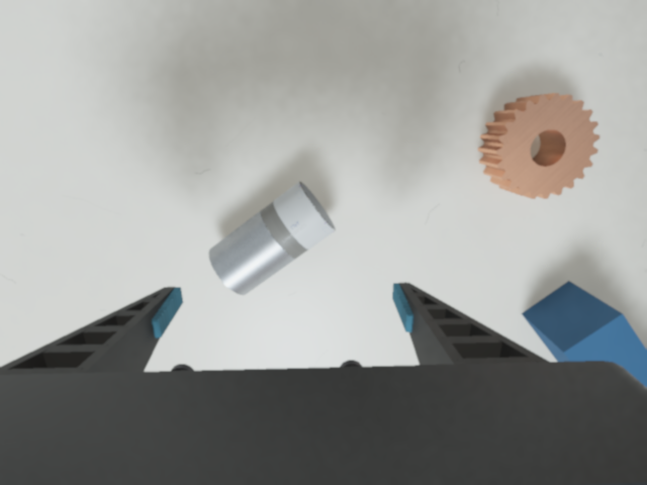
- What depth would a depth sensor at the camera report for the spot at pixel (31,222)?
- The depth is 18 cm.
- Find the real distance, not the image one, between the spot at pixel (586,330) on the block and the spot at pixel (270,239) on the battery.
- Roughly 14 cm in a straight line.
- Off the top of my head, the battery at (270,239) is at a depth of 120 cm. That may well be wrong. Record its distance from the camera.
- Close to 15 cm.
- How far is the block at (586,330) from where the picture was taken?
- Roughly 16 cm.
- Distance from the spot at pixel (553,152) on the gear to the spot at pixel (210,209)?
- It comes to 15 cm.
